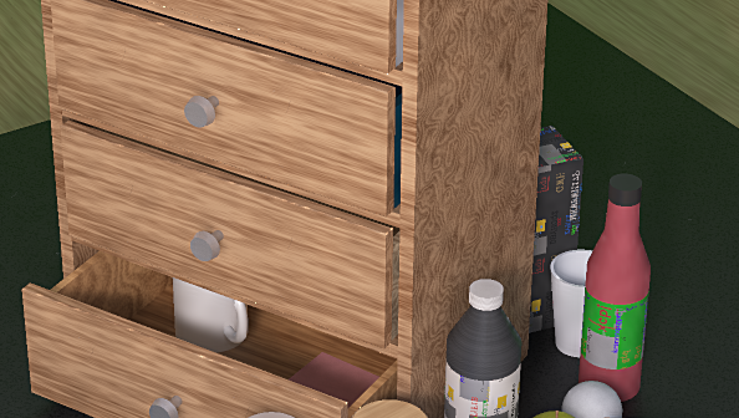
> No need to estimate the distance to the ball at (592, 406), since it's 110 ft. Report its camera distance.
Roughly 6.7 ft. The 110 ft figure must have the wrong number or unit.
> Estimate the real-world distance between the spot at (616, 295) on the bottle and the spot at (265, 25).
About 1.5 ft.
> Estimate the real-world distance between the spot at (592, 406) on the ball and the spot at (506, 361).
About 0.4 ft.
